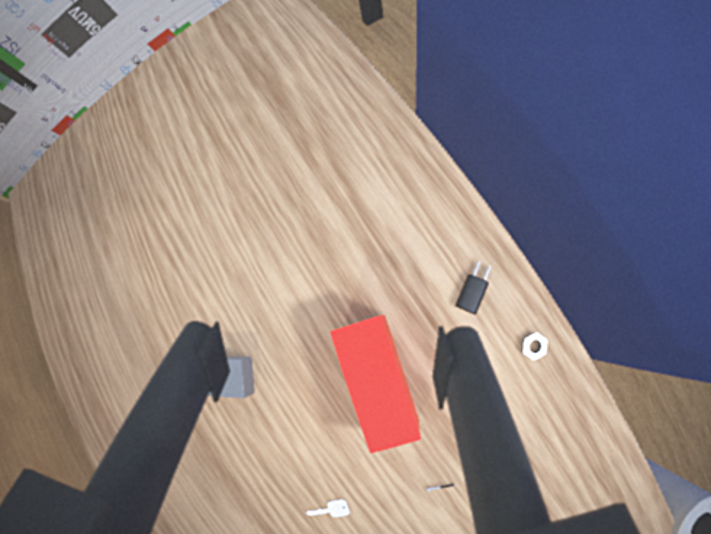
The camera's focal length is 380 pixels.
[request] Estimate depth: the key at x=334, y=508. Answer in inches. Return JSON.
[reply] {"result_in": 15.5}
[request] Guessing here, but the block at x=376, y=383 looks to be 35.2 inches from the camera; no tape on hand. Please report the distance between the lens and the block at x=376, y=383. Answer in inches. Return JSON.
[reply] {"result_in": 13.2}
